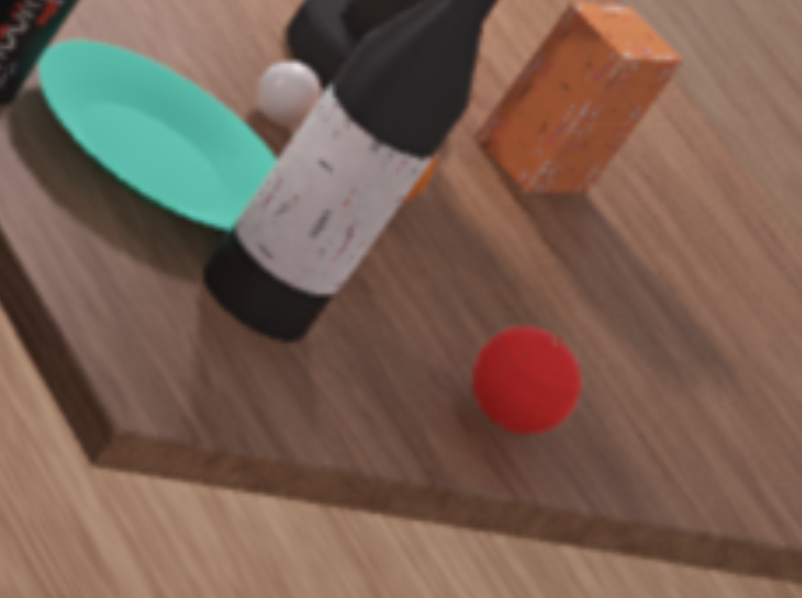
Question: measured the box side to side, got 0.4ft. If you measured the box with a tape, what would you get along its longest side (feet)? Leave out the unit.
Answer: 0.6

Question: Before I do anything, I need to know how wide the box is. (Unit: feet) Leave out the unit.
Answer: 0.4

